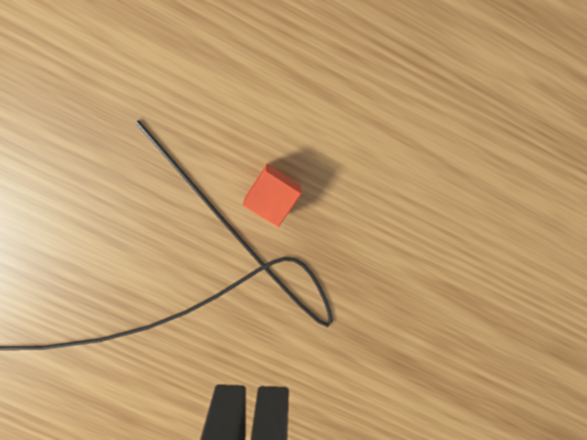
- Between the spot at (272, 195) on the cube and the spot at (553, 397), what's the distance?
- 32.9 centimeters
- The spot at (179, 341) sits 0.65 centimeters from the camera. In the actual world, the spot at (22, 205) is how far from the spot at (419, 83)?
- 33.4 centimeters
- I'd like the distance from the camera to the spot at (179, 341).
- About 45.5 centimeters, going by the photo. Is 0.65 centimeters a typo?
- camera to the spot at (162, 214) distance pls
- 42.5 centimeters
